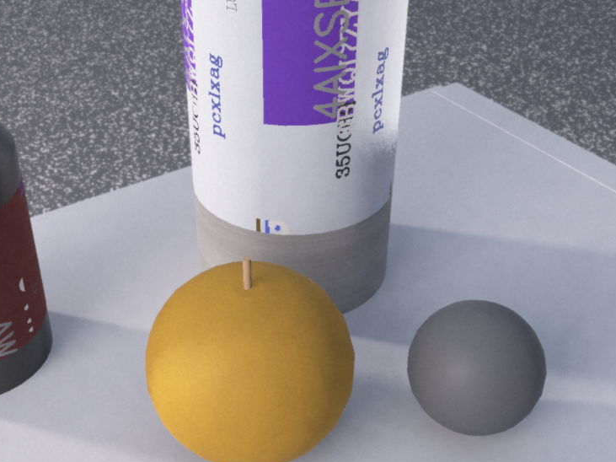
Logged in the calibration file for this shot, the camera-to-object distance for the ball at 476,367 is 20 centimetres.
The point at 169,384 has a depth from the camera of 18.9 centimetres.
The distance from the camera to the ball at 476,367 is 20 centimetres.
